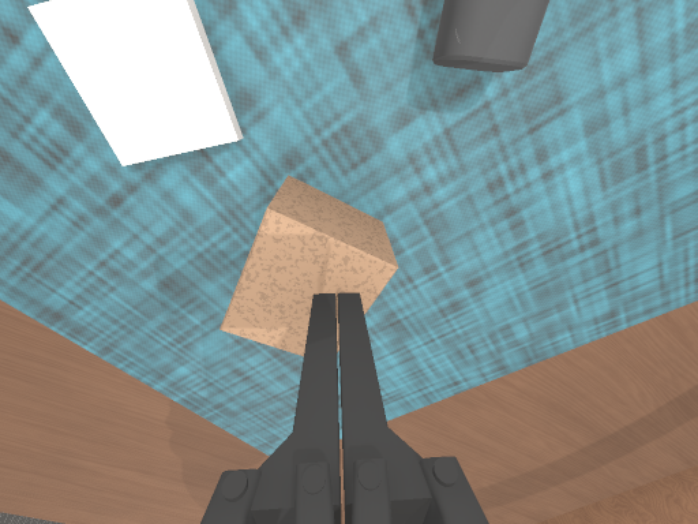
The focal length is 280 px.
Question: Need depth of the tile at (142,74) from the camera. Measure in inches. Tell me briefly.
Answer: 4.2 inches, roughly.

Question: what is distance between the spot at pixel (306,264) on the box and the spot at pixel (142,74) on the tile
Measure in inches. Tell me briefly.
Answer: ~3.8 inches

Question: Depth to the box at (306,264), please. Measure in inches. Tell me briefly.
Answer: Somewhere near 4.2 inches.

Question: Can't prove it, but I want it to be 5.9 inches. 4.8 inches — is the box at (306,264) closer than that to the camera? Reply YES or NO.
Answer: YES

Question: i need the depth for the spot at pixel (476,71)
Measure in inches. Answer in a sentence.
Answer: That's 4.5 inches.

